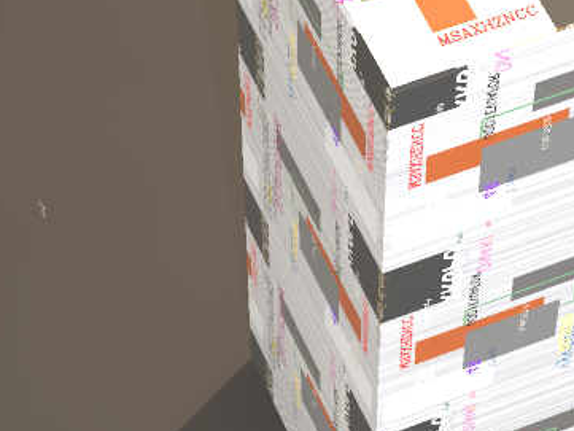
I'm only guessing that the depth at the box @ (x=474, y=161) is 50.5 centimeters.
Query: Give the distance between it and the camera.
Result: Around 46.6 centimeters
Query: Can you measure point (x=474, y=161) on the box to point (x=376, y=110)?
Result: Around 2.6 centimeters
